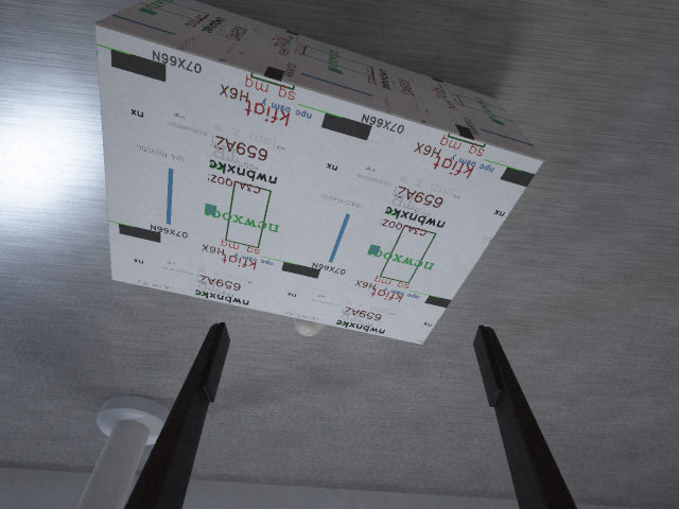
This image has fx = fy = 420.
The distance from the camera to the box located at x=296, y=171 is 0.221 metres.
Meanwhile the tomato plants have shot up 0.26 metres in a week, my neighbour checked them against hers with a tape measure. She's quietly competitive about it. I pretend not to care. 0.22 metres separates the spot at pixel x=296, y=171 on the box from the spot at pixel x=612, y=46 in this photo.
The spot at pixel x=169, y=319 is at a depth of 0.438 metres.
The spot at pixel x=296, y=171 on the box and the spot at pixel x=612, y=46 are 0.22 metres apart.
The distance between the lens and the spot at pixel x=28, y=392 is 0.529 metres.
